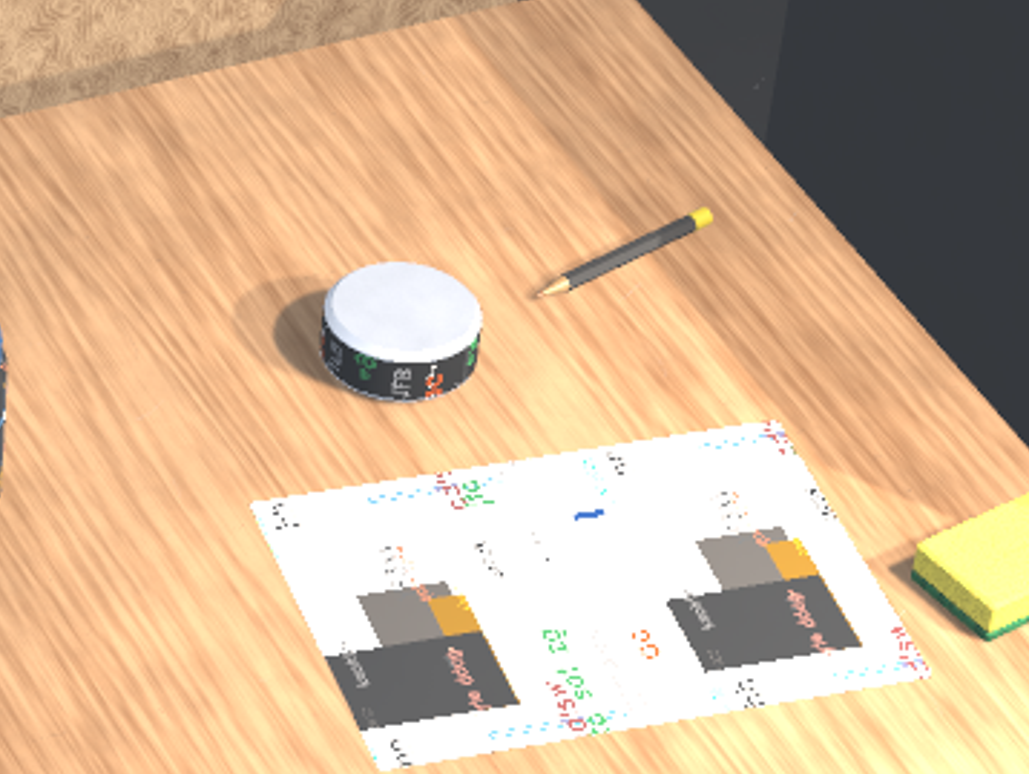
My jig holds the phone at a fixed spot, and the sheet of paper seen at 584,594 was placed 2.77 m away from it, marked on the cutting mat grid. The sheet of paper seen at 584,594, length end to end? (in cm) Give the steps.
Distance: about 277.0 cm, as given
Endpoints: (313, 637), (852, 547)
Size in pixels = sqrt((852 - 313)^2 + (637 - 547)^2) = 546 px
Focal length: about 5370 px
Physical size = distance * size in pixels / focal length = 277.0 * 546 / 5370 = 28.2 cm
